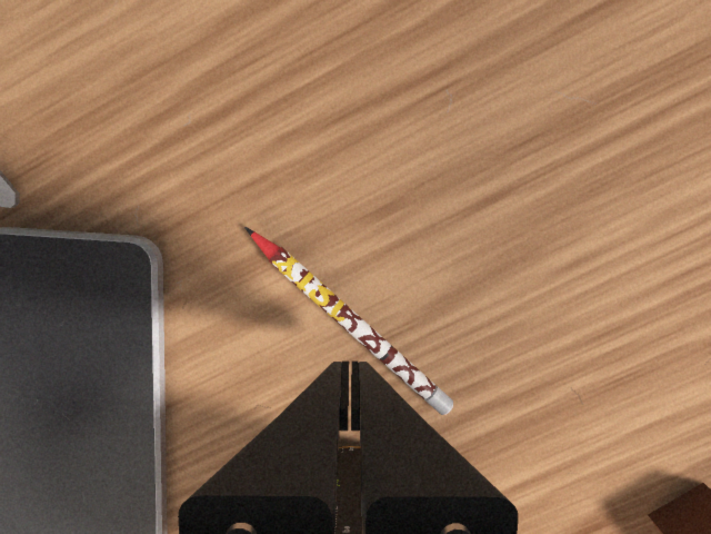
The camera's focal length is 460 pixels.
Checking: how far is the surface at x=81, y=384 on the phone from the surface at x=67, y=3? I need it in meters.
0.149 metres
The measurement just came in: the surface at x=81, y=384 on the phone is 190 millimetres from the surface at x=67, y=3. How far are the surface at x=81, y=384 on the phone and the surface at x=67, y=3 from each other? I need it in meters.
0.19 metres
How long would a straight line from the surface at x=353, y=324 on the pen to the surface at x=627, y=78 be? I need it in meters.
0.178 metres
